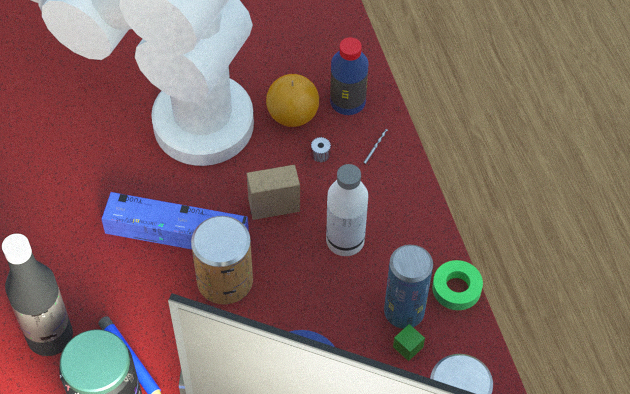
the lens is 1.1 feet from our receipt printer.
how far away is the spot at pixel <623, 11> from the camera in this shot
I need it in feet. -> 10.3 feet.
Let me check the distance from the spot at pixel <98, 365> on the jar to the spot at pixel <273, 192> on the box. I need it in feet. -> 1.2 feet.
